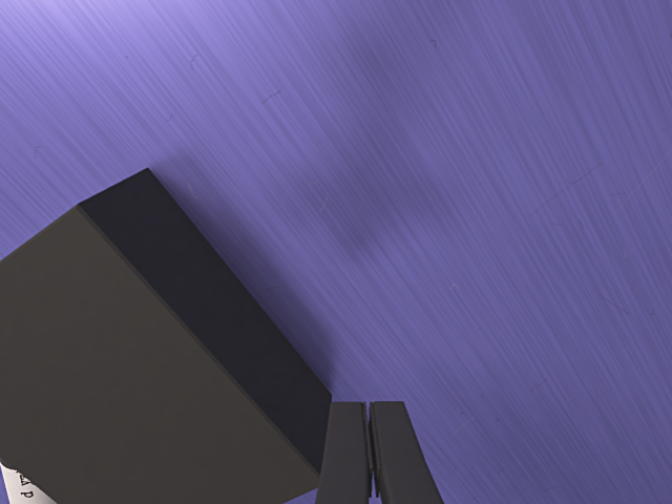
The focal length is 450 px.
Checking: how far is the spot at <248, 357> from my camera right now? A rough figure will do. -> 0.15 m
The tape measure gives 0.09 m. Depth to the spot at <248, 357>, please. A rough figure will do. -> 0.09 m
